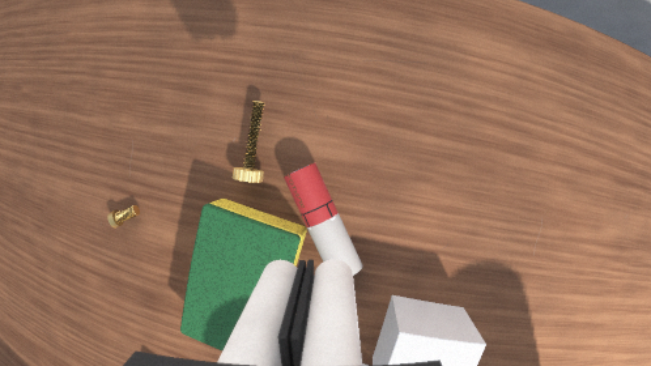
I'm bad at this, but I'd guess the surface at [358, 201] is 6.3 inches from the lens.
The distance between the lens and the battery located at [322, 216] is 7.9 inches.
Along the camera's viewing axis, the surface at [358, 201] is 8.6 inches out.
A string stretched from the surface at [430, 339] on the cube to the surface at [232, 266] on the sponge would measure 4.7 inches.
